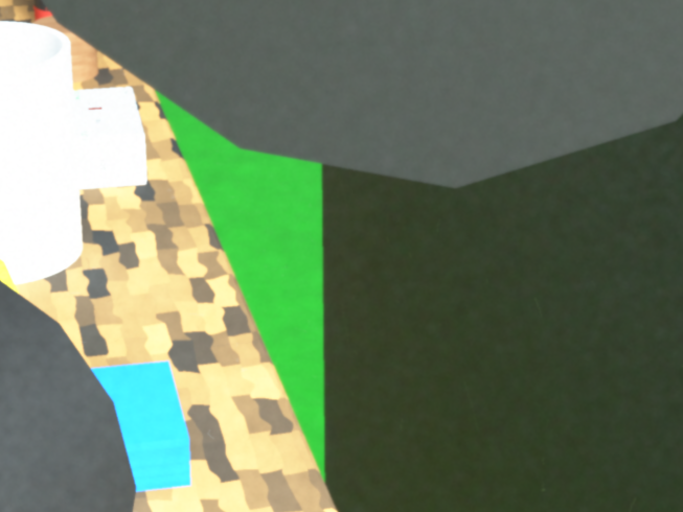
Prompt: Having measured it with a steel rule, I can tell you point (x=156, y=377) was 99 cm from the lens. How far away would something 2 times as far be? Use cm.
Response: That would be 198 cm.

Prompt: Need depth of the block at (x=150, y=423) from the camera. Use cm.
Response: 94.8 cm.

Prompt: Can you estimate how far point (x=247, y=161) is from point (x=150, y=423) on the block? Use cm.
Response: Straight line: 332.3 cm.

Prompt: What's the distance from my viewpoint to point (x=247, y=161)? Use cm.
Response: It's 425.8 cm away.

